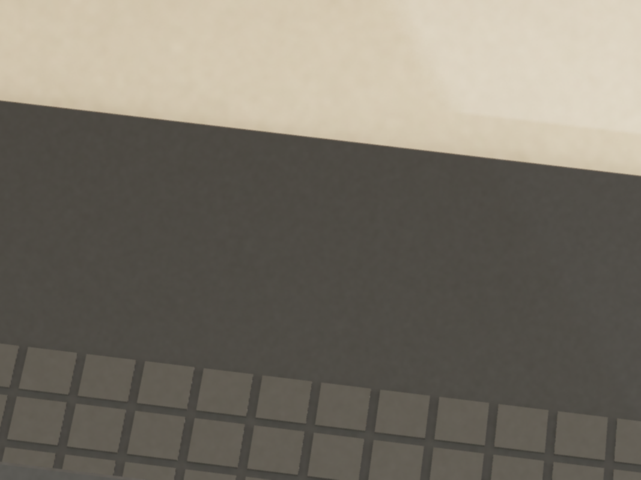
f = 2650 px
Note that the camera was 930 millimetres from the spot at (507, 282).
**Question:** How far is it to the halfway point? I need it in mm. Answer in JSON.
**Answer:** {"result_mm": 465}

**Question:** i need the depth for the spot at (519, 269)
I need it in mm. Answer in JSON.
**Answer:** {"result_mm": 933}

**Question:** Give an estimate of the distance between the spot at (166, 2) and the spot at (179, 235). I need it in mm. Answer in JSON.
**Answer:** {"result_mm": 120}

